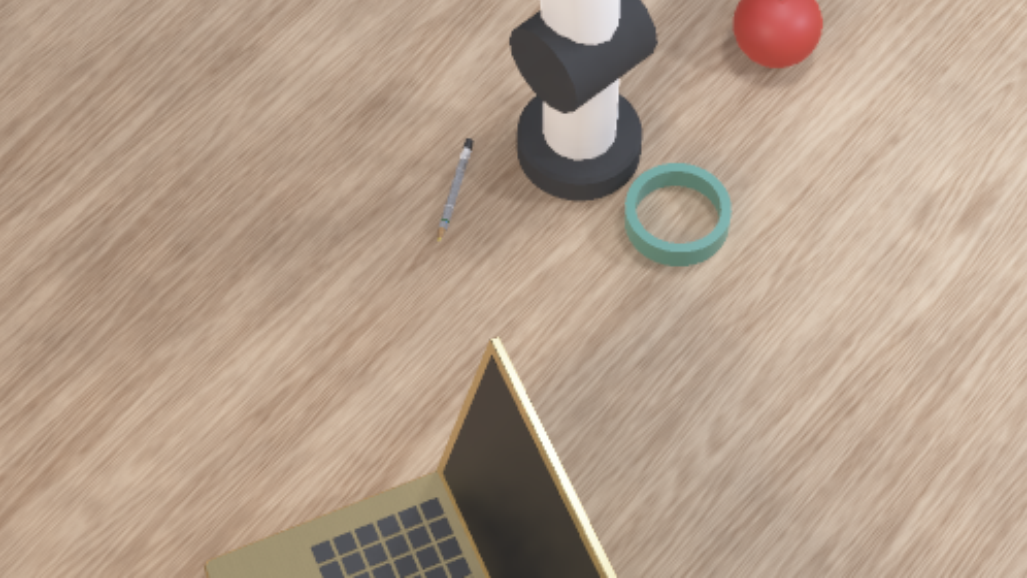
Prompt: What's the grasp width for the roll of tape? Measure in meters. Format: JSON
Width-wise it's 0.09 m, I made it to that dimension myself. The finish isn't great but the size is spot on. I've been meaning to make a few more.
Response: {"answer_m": 0.09}

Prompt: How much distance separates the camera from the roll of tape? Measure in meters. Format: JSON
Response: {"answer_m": 2.01}

